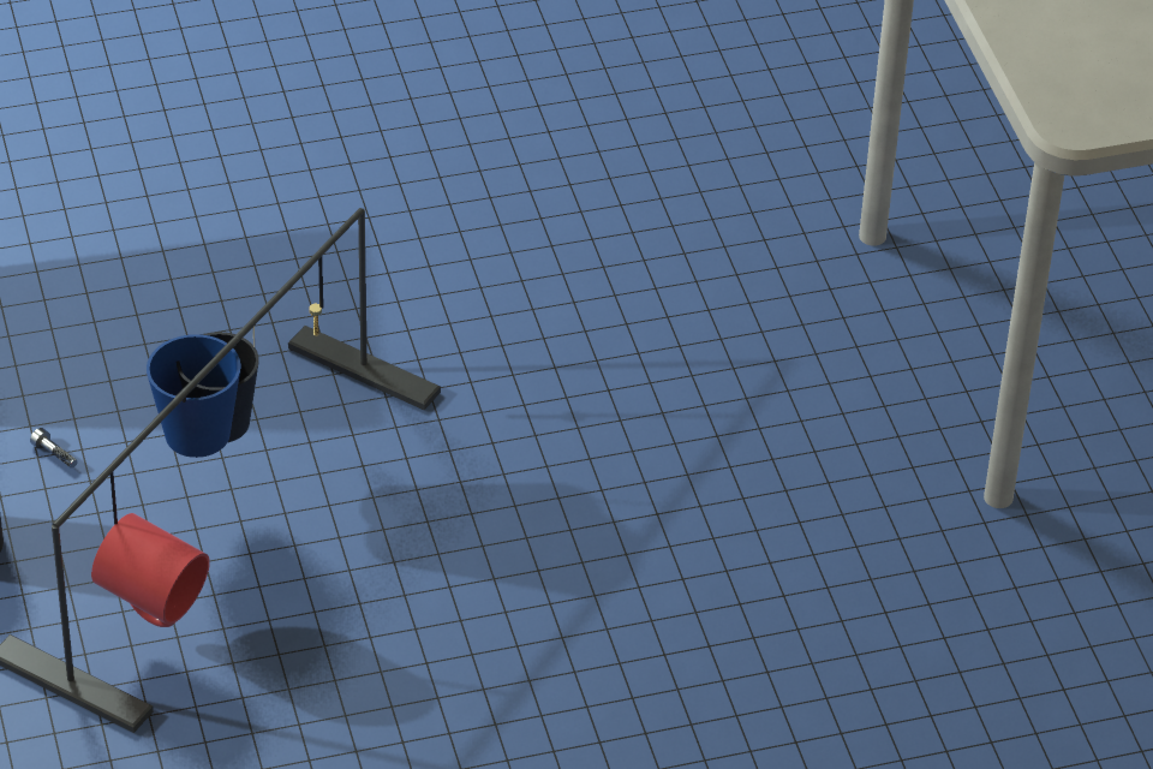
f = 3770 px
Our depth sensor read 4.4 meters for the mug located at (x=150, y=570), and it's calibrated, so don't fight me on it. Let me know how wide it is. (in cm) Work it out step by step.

Distance from the camera ≈ 440.0 cm, as given
Edges: (130, 603), (169, 534)
Size in the image = √((169 - 130)² + (603 - 534)²) = 79 px
True size = distance from the camera × size in the image / focal length = 440.0 × 79 / 3770 = 9.2 cm
